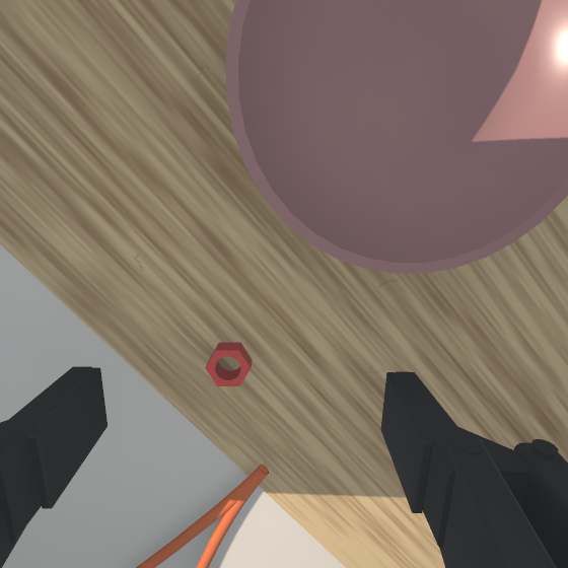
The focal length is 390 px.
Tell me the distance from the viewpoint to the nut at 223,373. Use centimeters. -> approximately 13.2 centimetres
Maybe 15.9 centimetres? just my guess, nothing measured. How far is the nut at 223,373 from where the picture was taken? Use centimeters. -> approximately 13.2 centimetres
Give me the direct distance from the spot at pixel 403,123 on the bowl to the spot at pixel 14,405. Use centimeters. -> approximately 15.8 centimetres
